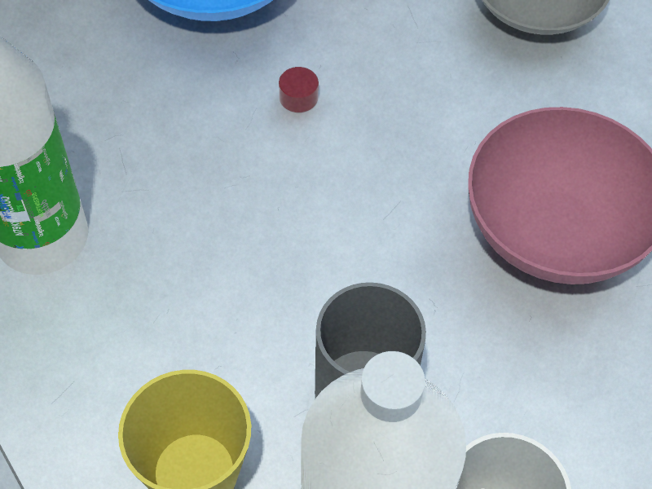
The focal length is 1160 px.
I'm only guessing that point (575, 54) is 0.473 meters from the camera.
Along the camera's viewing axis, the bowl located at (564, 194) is 0.976 meters out.
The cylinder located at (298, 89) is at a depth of 1.007 meters.
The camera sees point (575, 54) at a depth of 1.062 meters.
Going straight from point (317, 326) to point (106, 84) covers 0.367 meters.
